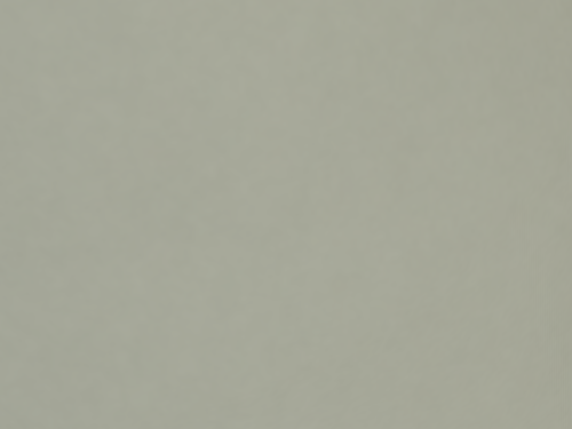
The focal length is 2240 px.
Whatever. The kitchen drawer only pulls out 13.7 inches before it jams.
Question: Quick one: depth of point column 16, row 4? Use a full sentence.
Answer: The camera depth at point column 16, row 4 is 6.1 inches.

